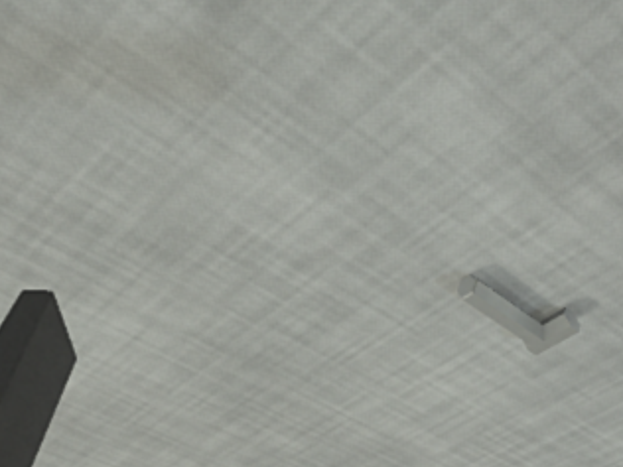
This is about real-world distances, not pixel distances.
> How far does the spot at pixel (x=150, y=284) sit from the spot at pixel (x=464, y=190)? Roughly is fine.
~3 inches
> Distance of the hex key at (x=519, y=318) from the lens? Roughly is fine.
~8 inches
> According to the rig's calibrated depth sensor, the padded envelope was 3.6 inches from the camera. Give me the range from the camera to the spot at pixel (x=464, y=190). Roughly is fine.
~7 inches
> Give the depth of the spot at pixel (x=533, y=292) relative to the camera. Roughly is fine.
~8 inches
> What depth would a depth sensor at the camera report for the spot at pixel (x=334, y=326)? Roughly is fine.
~8 inches
